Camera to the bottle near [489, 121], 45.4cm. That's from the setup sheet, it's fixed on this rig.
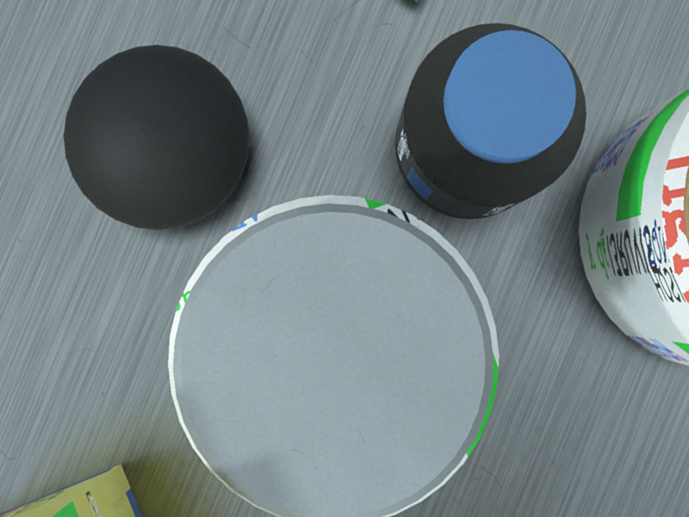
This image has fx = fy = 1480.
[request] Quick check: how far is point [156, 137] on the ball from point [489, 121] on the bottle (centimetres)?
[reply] 13.8cm
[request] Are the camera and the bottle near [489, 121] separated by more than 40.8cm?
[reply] yes
